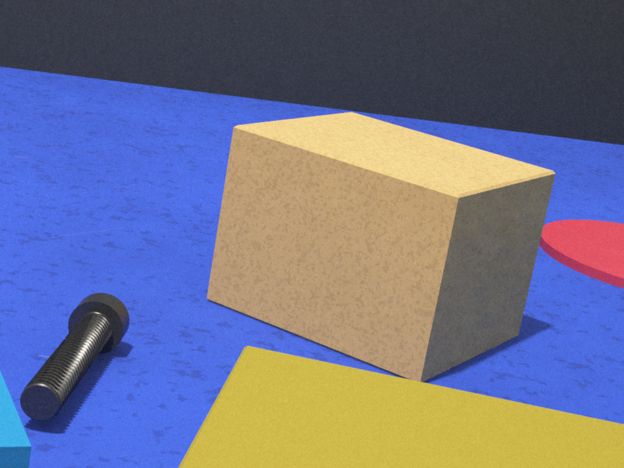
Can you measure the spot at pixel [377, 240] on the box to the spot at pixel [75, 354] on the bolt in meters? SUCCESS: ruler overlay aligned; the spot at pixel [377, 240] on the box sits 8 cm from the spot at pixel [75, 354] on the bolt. 0.08m
